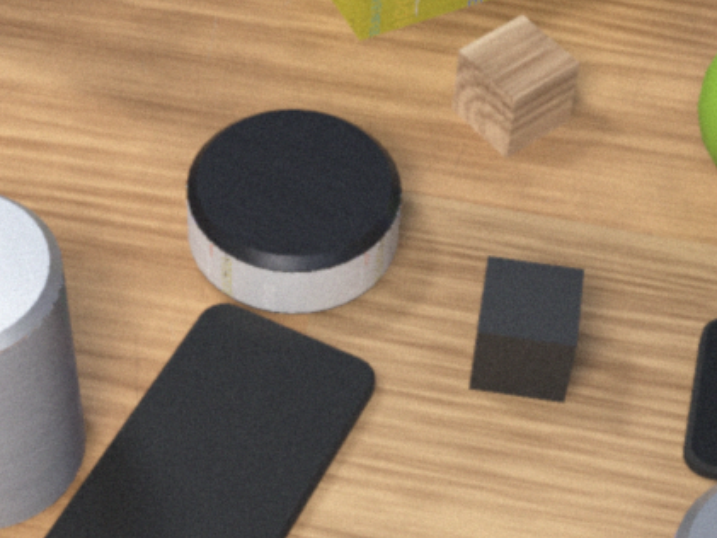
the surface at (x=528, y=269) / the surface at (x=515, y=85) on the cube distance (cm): 10
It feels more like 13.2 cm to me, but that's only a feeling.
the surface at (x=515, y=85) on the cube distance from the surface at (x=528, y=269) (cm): 10
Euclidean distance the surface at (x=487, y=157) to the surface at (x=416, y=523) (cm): 18.6
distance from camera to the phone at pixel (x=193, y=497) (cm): 66.9
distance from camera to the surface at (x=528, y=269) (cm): 70.5
